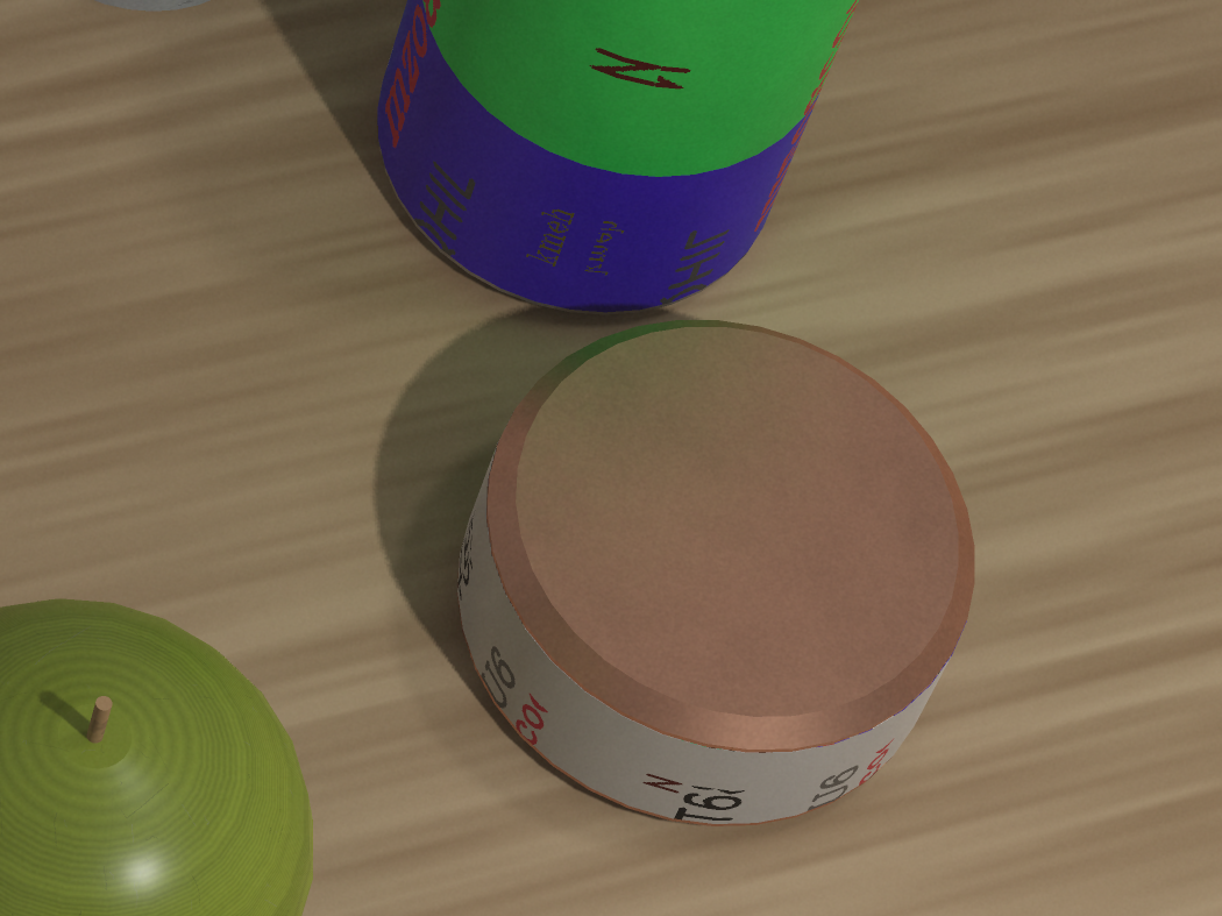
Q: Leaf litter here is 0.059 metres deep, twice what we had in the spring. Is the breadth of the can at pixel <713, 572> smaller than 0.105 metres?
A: Yes.
